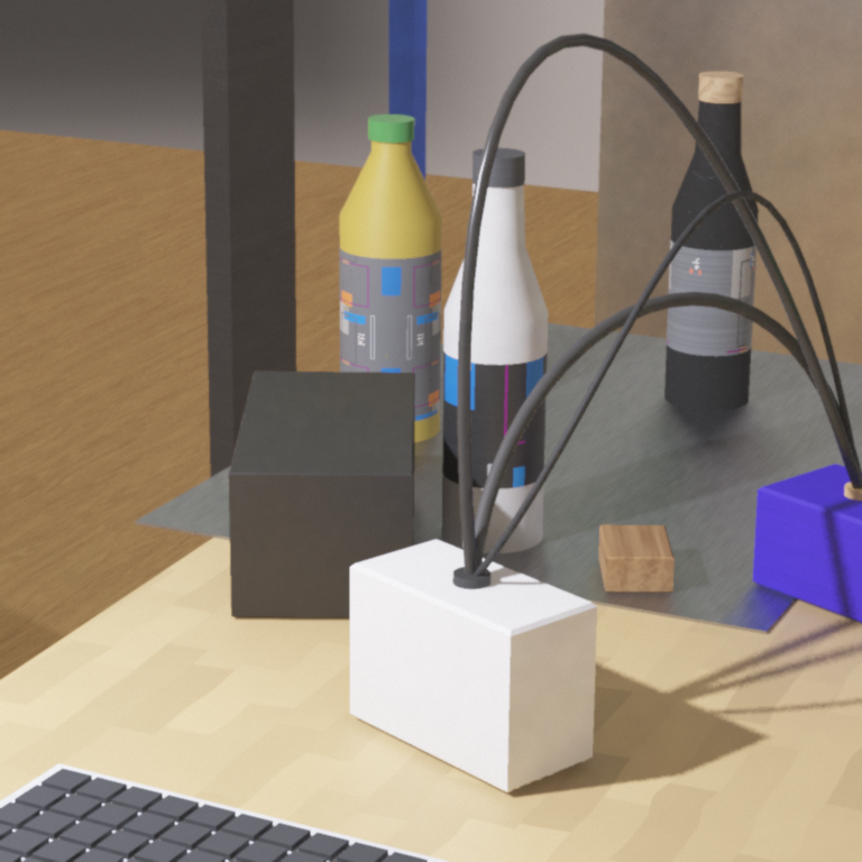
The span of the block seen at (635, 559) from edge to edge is 4 cm.
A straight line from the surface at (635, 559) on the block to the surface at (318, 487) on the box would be 19 cm long.
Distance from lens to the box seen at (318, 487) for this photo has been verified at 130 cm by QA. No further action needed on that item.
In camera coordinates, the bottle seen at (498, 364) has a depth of 139 cm.
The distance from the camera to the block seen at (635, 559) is 137 cm.
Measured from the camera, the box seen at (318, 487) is 130 cm away.
